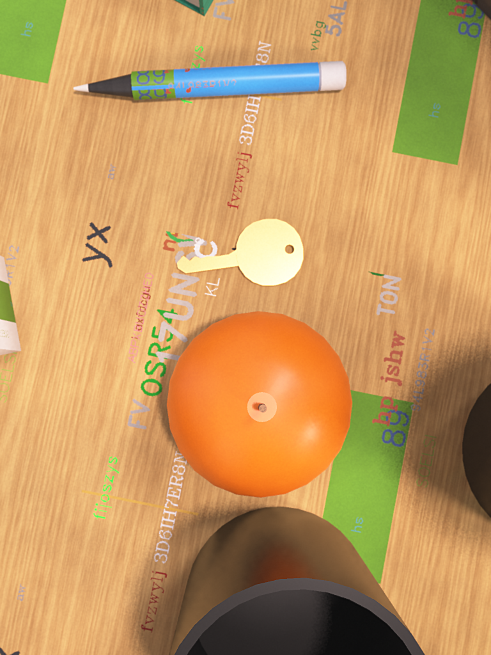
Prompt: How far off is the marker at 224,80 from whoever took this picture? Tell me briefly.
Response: About 29.7 centimeters.

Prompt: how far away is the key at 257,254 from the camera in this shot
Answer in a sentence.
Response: It's about 30 centimeters away.

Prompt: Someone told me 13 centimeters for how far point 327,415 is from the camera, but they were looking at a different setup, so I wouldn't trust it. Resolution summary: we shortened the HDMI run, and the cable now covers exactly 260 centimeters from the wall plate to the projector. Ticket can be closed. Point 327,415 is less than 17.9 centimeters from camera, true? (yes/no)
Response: no

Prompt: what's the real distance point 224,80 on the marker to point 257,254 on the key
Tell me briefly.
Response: Approximately 7.2 centimeters.

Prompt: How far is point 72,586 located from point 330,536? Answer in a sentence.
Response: It's about 11 centimeters.

